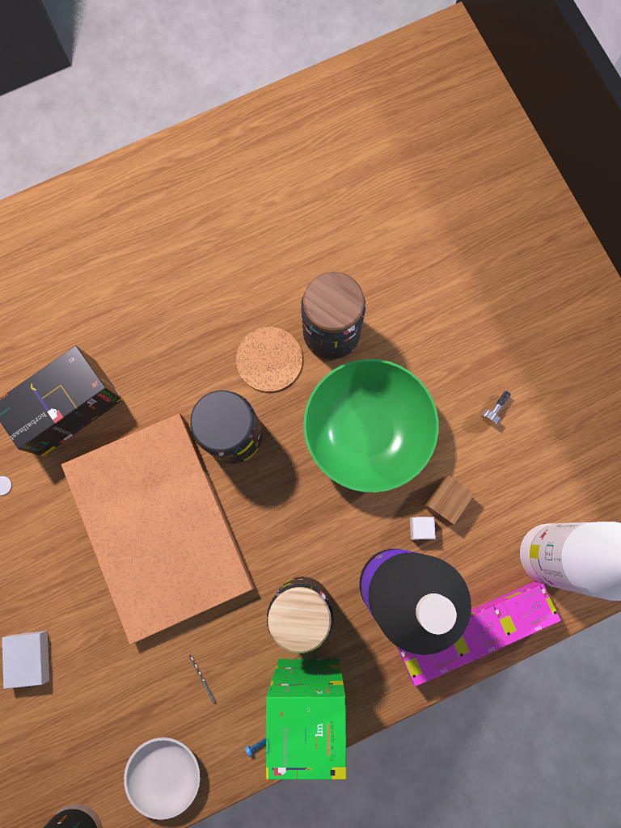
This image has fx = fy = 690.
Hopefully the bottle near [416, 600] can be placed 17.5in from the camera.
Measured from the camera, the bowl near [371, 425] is 34.8in away.
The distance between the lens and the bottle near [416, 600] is 22.5in.
